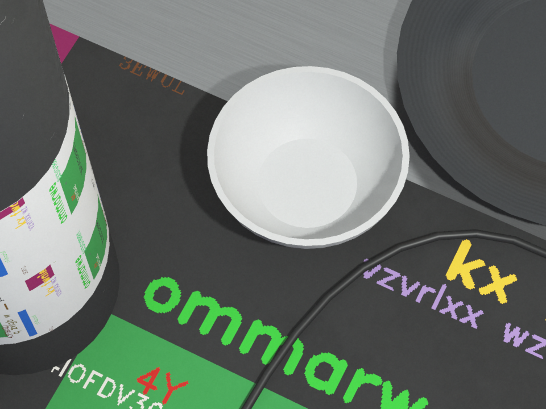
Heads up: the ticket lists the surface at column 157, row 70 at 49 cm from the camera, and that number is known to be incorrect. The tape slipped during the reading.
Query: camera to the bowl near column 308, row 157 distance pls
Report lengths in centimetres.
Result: 63.5 centimetres
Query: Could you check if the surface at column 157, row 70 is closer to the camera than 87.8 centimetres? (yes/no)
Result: yes
